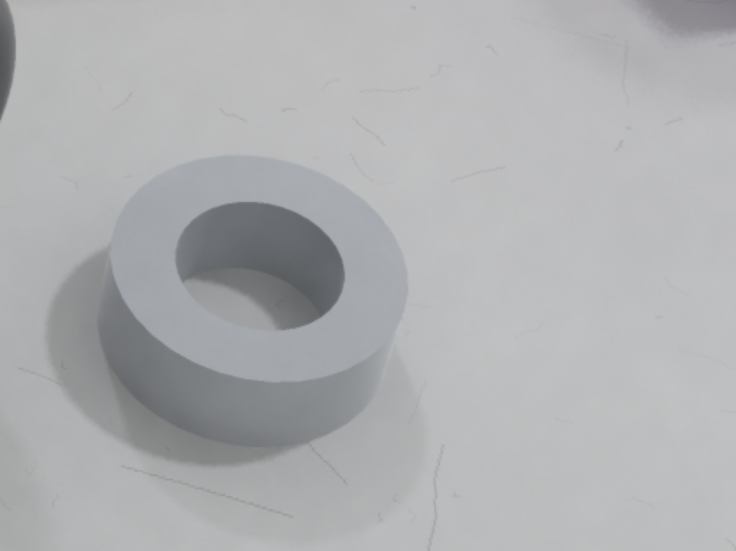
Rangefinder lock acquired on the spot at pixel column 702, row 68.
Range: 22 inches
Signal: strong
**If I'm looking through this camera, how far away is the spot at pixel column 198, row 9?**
Seen from the camera, the spot at pixel column 198, row 9 lies at a depth of 21.5 inches.

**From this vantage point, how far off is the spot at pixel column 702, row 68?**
The depth of the spot at pixel column 702, row 68 is 22 inches.

